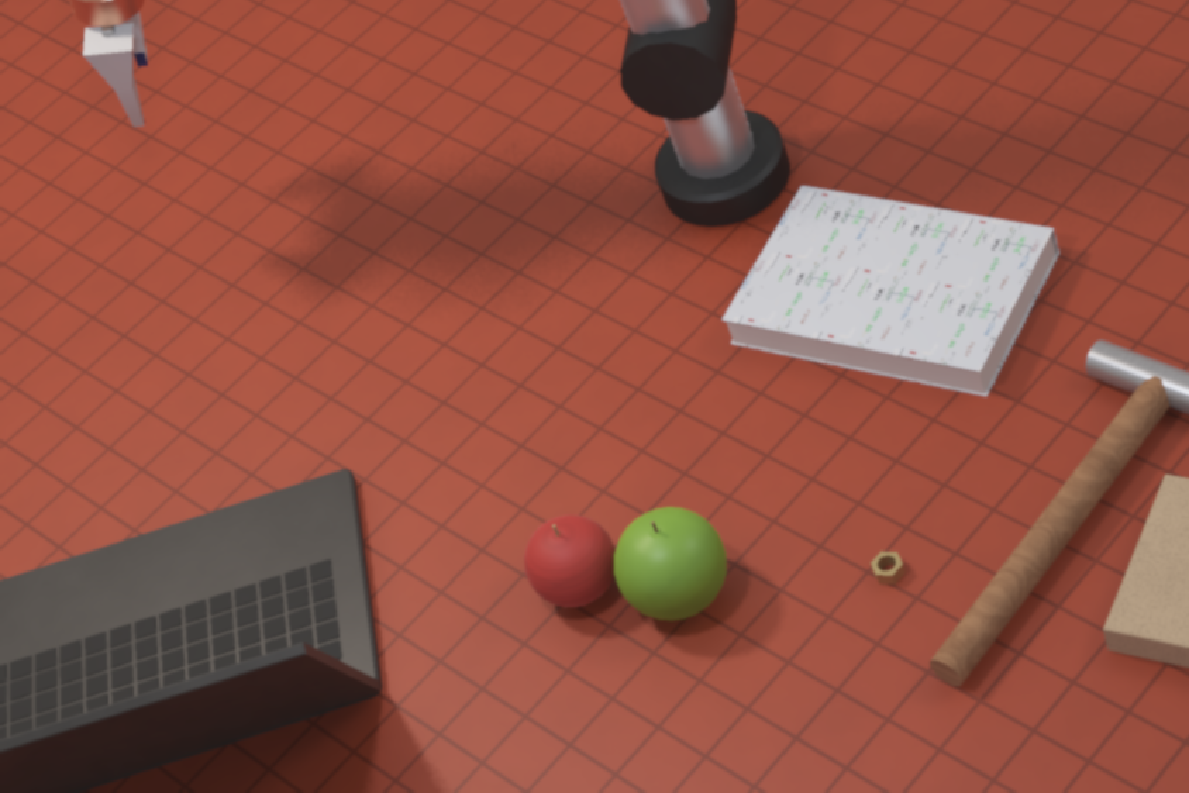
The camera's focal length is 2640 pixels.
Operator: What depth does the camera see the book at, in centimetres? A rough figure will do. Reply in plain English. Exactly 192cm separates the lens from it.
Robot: It's 192cm, as stated.
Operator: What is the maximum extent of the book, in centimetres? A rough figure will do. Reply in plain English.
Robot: 21cm end to end.
